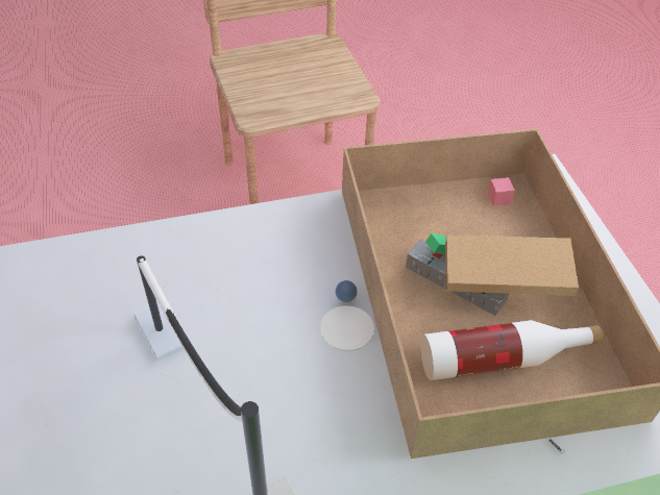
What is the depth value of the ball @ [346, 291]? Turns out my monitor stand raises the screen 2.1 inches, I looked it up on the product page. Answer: 51.1 inches
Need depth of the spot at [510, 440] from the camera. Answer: 44.8 inches
